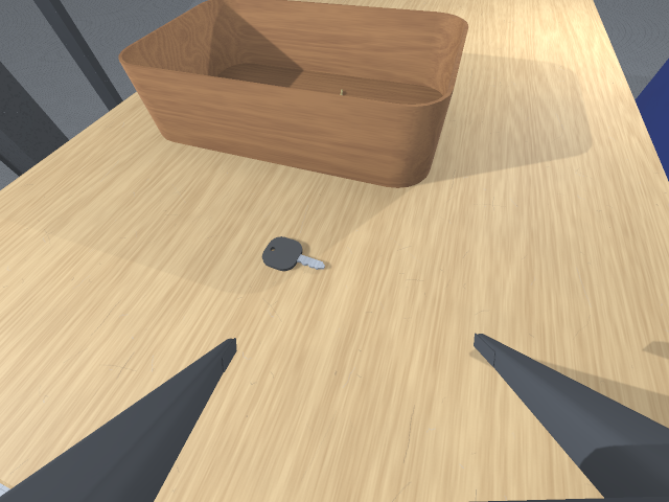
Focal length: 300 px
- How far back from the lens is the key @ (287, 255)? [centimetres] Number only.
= 22.3
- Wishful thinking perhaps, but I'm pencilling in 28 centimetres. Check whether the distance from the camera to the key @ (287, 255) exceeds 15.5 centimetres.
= Yes.
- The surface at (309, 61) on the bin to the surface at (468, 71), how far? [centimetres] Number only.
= 20.6
